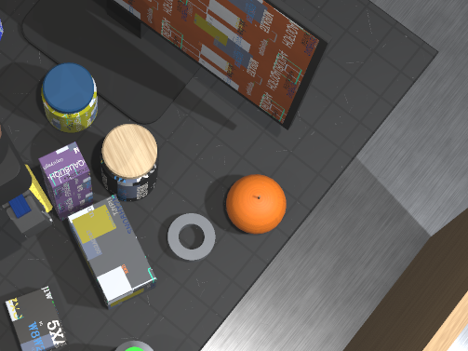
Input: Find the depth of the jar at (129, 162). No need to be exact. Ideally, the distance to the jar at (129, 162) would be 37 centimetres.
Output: That's 146 centimetres.
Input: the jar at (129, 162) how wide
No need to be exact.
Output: 7 centimetres
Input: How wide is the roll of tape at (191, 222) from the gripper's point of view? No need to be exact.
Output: The roll of tape at (191, 222): about 6 centimetres.
